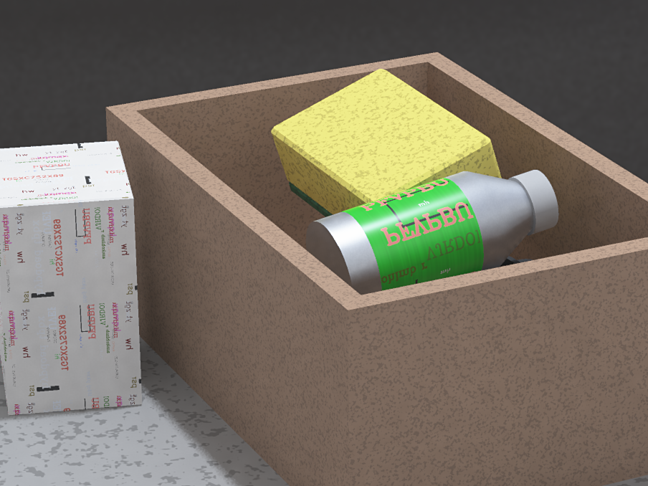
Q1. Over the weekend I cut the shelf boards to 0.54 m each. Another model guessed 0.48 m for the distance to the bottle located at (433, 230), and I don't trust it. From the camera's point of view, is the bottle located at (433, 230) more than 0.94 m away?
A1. yes

